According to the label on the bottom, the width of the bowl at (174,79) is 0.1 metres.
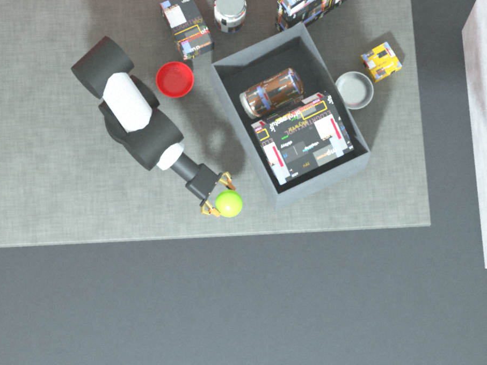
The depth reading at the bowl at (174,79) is 4.27 metres.
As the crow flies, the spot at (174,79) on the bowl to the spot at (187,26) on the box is 0.15 metres.
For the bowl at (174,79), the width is 0.1 metres.
